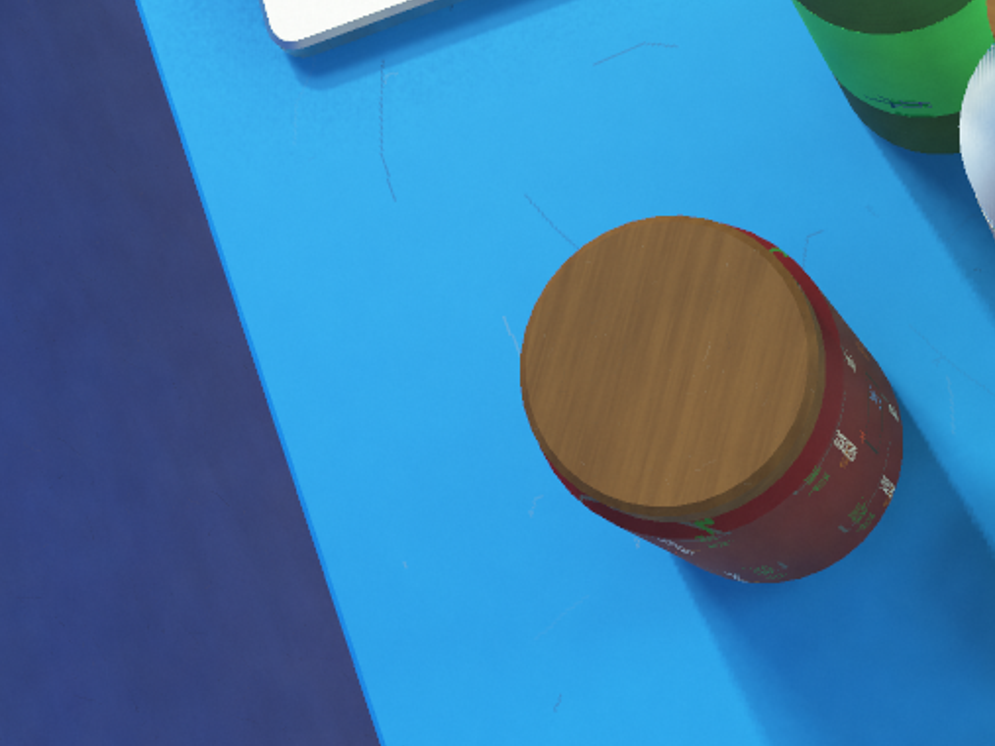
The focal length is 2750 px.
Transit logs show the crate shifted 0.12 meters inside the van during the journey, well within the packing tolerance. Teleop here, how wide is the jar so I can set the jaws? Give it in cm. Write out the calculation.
Depth ≈ 62.2 cm
Opposite edges: (644, 539), (786, 255)
Span in the image = sqrt((786 - 644)^2 + (539 - 255)^2) = 318 px
Real span = depth * span in the image / focal length = 62.2 * 318 / 2750 = 7.2 cm
